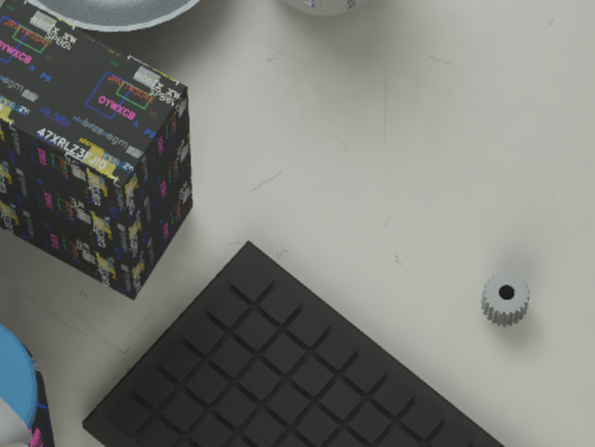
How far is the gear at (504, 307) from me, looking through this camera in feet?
Around 6 feet.
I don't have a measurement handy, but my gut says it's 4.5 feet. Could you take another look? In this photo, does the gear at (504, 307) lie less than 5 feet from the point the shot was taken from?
No.
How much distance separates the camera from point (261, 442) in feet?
Around 5.9 feet.
